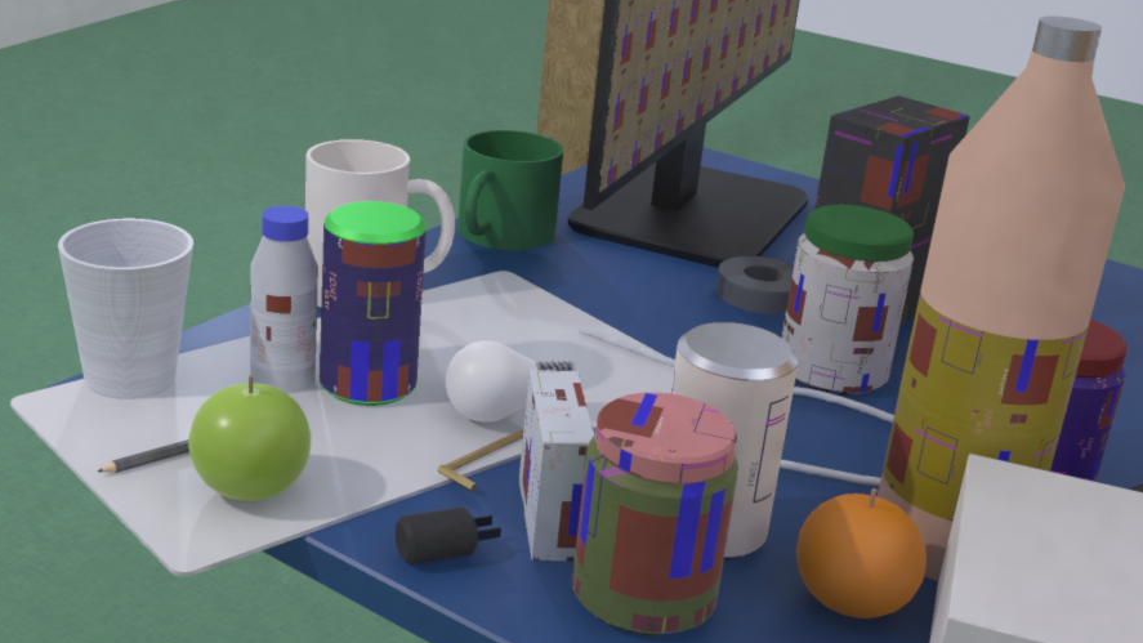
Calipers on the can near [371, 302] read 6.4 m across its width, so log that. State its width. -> Roughly 6.4 cm. The 6.4 m figure must have the wrong number or unit.
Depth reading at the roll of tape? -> 115.2 cm.
